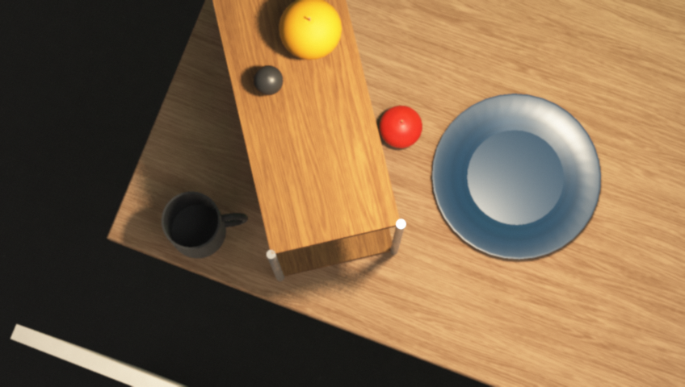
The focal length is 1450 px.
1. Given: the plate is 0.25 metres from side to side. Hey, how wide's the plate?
0.25 metres
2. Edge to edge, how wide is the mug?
About 0.1 metres
